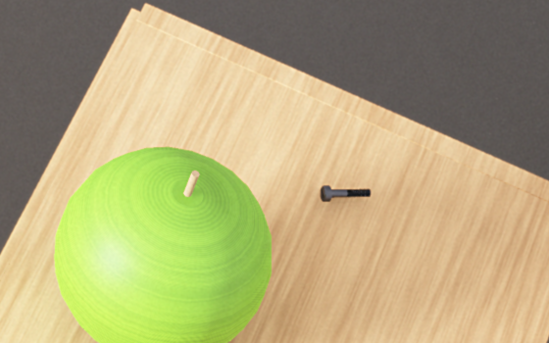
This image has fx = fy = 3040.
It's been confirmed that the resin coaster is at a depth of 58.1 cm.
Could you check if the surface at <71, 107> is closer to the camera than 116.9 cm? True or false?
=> False.
